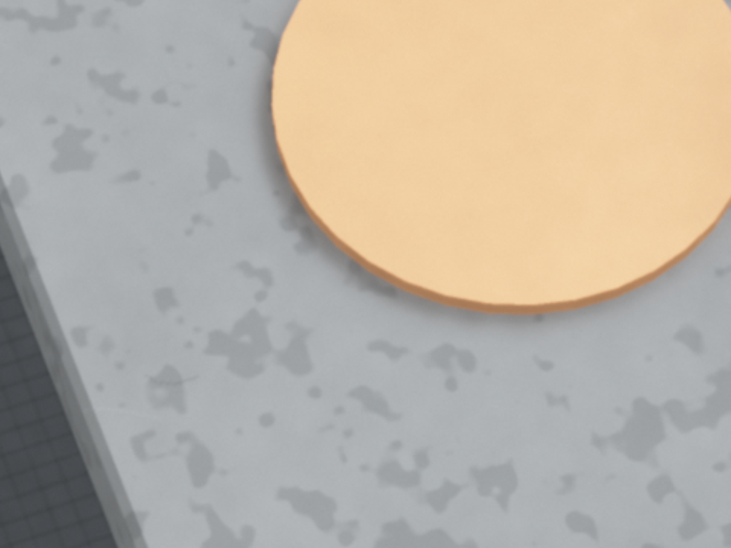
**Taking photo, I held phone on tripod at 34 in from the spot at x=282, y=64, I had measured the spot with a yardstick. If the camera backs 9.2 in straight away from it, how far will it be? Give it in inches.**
43.2

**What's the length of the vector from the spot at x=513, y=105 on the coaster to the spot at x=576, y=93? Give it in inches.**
0.5

